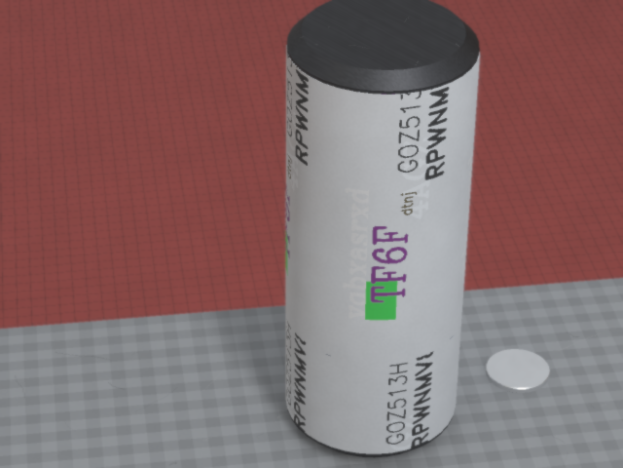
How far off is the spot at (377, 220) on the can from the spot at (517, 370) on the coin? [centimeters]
10.9
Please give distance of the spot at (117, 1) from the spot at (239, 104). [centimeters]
29.3
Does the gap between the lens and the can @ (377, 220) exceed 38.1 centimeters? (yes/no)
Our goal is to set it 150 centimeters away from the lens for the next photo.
Yes
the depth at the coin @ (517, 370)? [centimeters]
58.5
